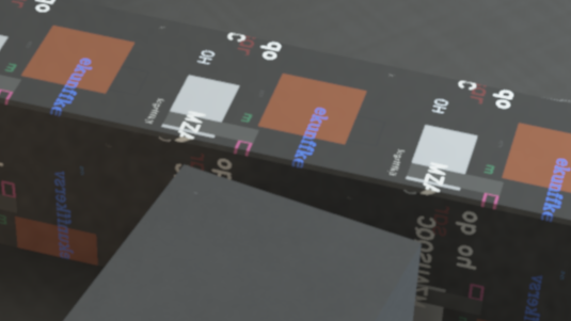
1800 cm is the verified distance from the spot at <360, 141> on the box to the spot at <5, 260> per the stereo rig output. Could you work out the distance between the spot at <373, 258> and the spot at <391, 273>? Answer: ~0.5 cm
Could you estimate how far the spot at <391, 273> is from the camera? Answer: ~36 cm
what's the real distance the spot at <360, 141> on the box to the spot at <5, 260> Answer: It looks closer to 8.9 cm, so I'd double-check that 1800 cm.
